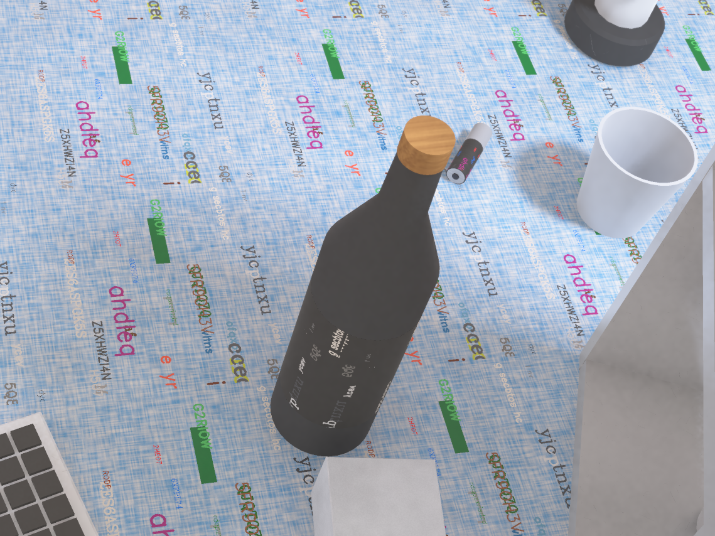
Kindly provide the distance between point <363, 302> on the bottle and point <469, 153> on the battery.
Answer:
36.9 cm
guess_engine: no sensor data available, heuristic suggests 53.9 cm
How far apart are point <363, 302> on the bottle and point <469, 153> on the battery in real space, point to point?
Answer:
36.9 cm
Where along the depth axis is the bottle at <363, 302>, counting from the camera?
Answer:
82.5 cm
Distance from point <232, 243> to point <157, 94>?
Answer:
16.7 cm
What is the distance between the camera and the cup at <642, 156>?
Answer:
117.2 cm
